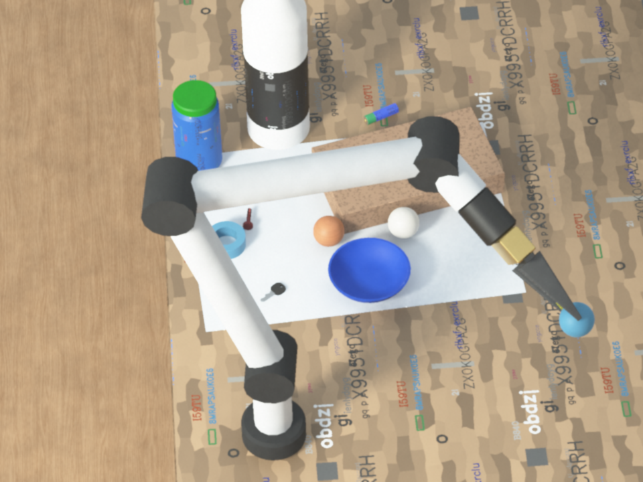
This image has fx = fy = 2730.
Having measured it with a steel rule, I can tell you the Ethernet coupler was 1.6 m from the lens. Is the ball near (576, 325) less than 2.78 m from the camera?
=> nope
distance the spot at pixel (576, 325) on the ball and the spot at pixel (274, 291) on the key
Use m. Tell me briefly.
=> 0.53 m or so.
